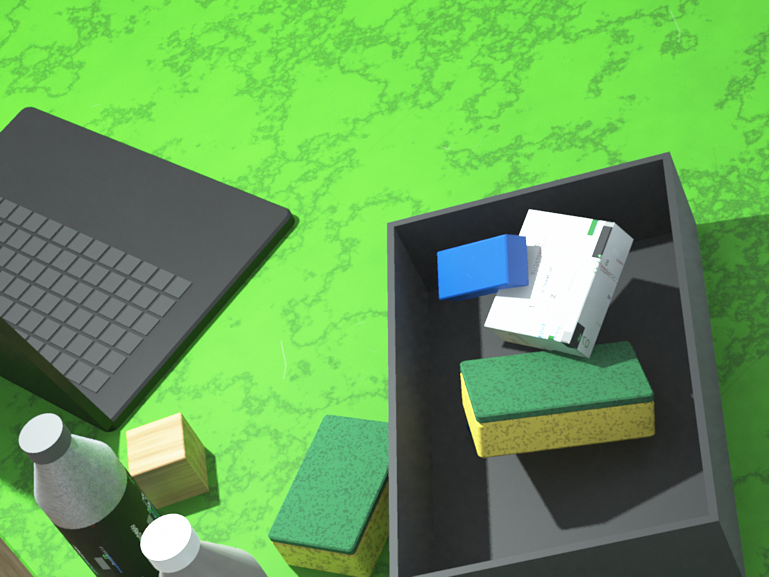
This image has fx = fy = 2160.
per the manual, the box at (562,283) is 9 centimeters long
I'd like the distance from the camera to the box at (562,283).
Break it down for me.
Actual size = 9.0 cm (your figure)
Opposite edges: (534, 347), (583, 218)
Size in the image = √((583 − 534)² + (347 − 218)²) = 138 px
Depth = focal length × actual size / size in the image = 2160 × 9.0 / 138 = 140.9 cm
